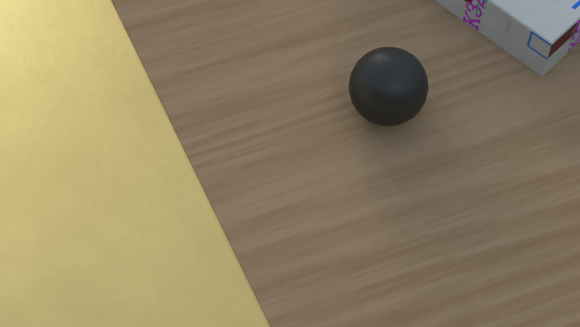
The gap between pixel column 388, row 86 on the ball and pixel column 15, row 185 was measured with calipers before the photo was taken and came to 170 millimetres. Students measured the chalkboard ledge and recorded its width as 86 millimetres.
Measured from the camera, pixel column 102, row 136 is 711 millimetres away.
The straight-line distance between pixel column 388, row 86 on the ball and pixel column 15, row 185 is 170 millimetres.
